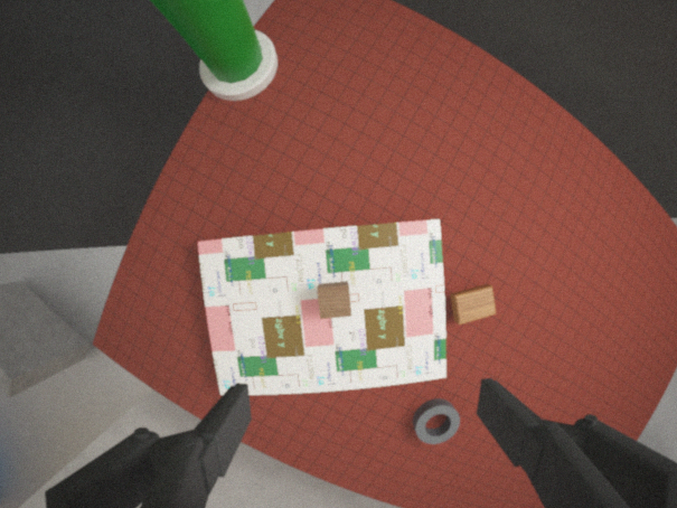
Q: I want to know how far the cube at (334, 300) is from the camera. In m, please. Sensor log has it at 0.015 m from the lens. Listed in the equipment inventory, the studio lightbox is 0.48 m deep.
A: That 0.015 m doesn't fit this picture. I'd estimate 0.311 m.
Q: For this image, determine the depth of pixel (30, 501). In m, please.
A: Roughly 0.278 m from the viewpoint.
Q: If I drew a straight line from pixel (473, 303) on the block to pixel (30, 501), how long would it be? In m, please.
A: Around 0.713 m, point to point.
